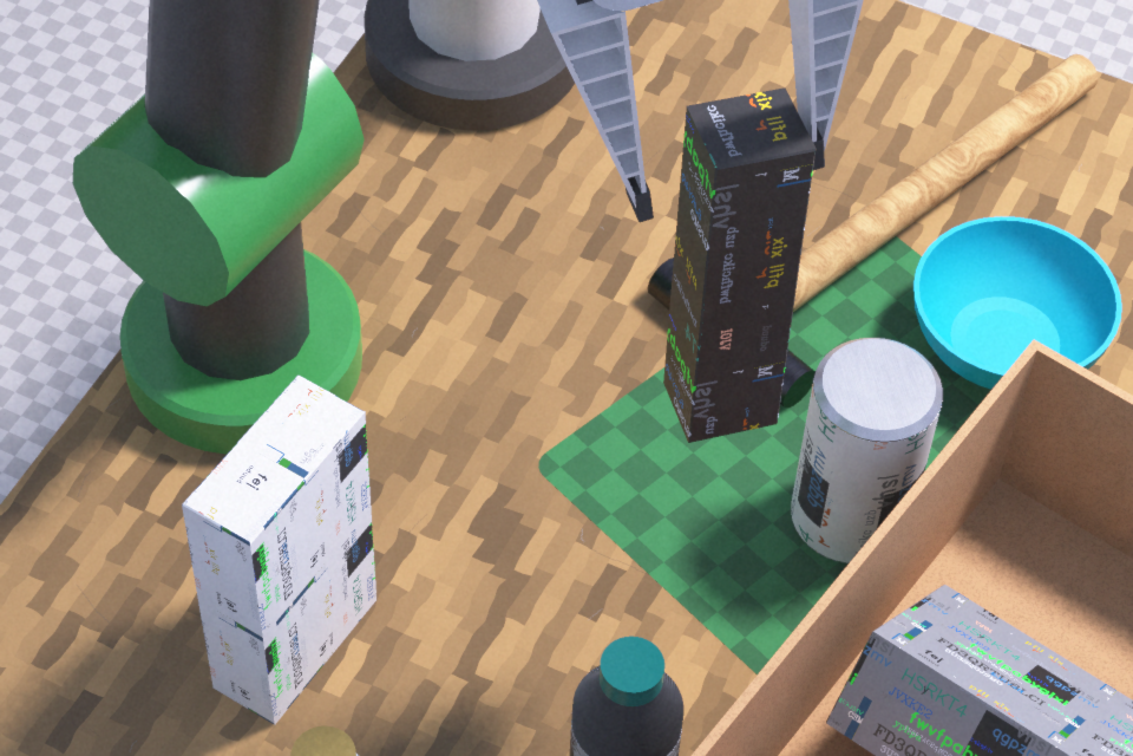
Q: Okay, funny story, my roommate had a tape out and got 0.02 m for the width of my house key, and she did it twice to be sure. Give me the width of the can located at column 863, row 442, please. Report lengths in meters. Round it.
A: 0.06
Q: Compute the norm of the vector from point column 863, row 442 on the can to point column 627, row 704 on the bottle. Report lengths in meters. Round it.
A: 0.2
